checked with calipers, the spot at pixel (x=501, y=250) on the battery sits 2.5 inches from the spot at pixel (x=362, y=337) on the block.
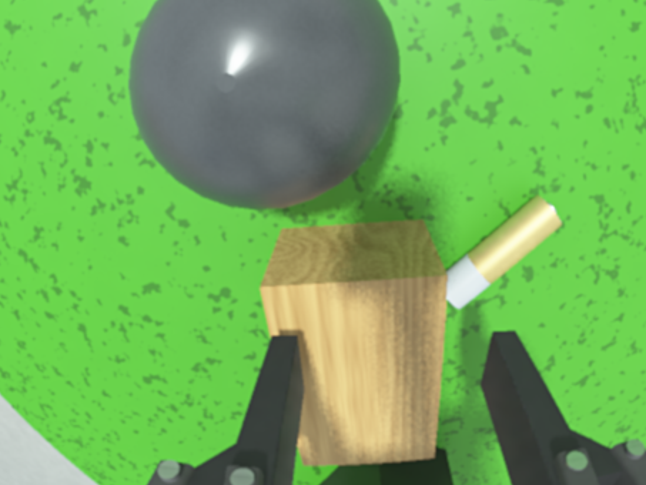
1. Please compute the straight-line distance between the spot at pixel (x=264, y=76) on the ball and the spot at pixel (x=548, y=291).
Approx. 6.2 inches.
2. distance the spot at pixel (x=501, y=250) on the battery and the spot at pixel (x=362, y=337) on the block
2.5 inches.
